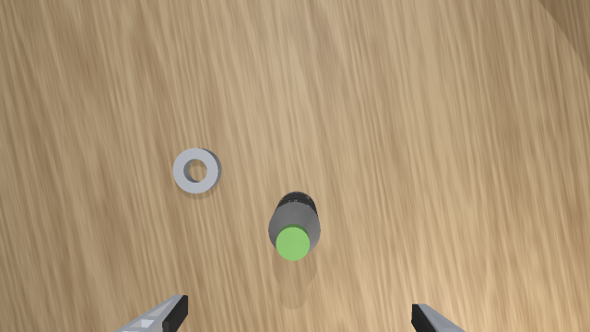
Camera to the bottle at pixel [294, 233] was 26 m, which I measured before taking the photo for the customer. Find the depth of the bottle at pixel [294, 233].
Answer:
It looks closer to 0.268 m, so I'd double-check that 26 m.
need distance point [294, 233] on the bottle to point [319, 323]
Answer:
Around 0.232 m
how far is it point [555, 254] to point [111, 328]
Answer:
Around 0.633 m
